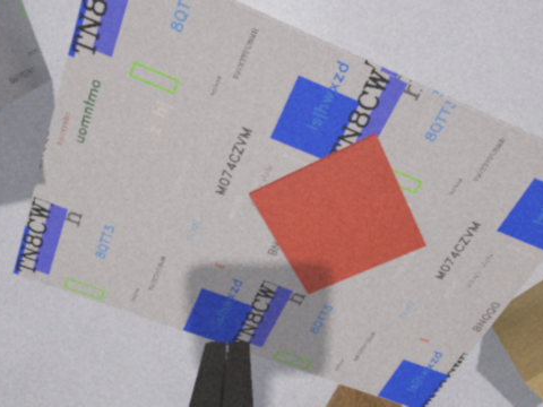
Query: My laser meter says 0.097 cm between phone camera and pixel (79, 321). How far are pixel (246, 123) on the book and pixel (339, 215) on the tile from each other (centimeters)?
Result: 4.9 cm.
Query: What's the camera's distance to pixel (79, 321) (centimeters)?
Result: Roughly 24 cm. The 0.097 cm figure must have the wrong number or unit.
